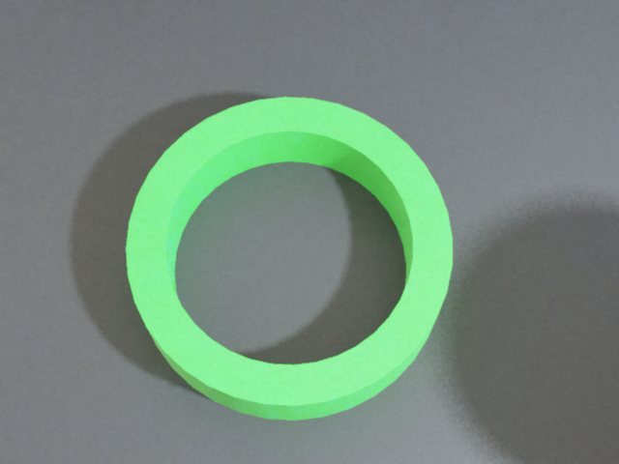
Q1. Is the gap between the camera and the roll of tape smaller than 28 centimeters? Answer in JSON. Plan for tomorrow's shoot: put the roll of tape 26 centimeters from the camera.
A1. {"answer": false}

